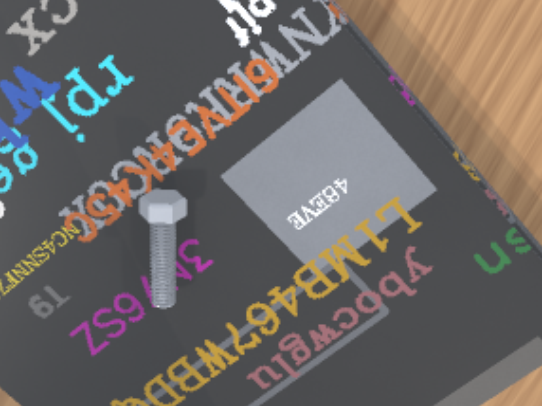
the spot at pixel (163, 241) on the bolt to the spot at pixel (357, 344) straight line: 56 millimetres
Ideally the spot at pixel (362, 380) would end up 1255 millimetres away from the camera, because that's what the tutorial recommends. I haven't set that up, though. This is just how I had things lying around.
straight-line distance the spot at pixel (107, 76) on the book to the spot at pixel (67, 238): 42 millimetres
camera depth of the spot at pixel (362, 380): 244 millimetres
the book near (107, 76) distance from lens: 211 millimetres
